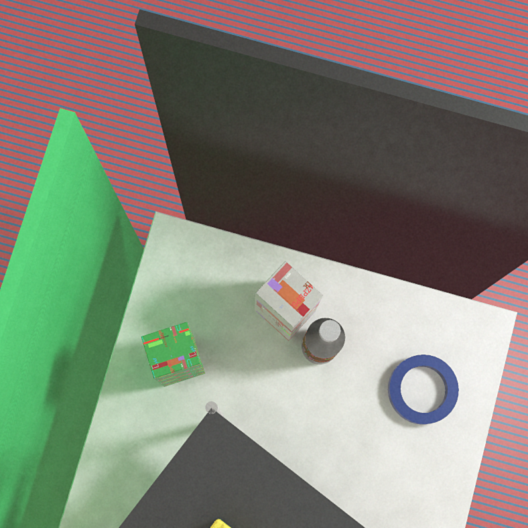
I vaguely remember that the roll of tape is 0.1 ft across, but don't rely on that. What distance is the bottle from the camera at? 5.2 ft
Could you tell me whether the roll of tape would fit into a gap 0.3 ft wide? no
